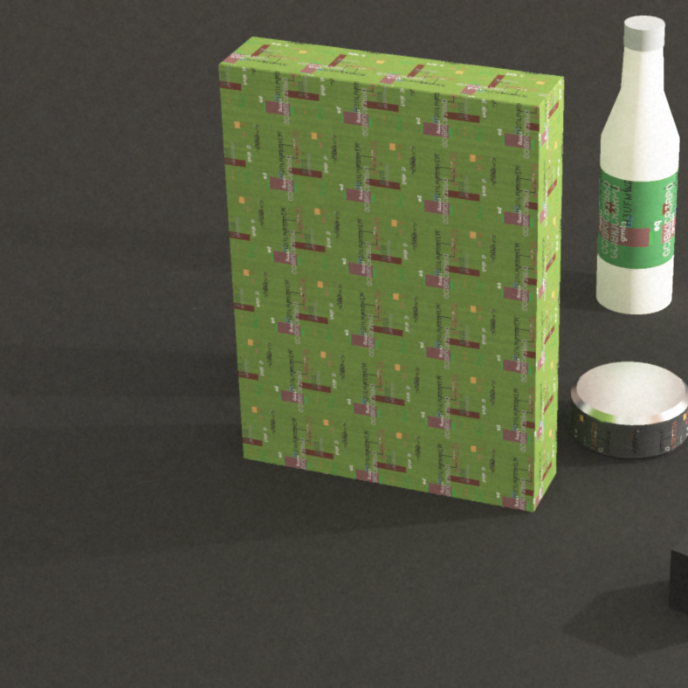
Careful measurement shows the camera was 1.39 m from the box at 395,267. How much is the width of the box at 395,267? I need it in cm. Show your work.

Distance from the camera ≈ 139.0 cm (as stated)
Edge pixels: (231, 271), (559, 277)
Span in pixels = √((559 − 231)² + (277 − 271)²) = 328 px
Focal length ≈ 2120 px
True span = distance from the camera × span in pixels ÷ focal length = 139.0 × 328 ÷ 2120 = 21.5 cm
